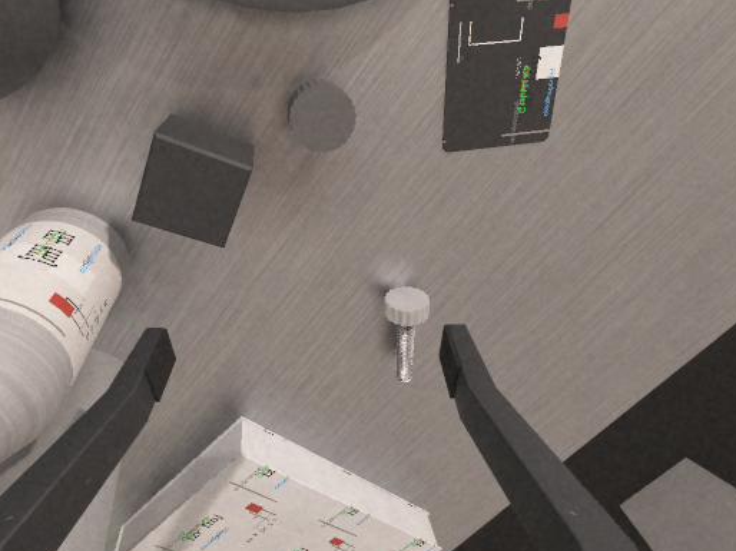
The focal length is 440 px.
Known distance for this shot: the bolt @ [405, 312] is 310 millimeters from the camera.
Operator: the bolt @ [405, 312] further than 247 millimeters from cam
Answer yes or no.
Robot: yes
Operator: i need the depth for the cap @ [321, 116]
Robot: 236 millimeters
